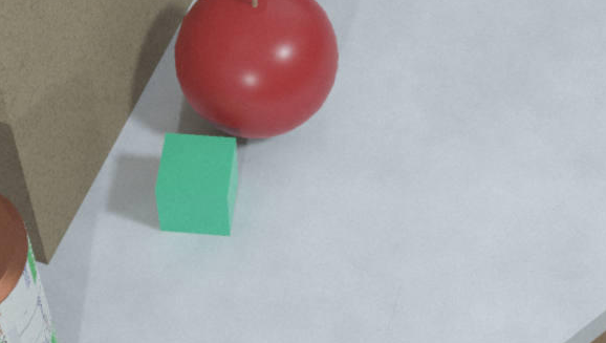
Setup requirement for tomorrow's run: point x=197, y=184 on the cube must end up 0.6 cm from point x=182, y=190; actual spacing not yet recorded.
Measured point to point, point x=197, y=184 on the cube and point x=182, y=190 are 0.7 cm apart.
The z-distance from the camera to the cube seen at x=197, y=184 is 63.5 cm.
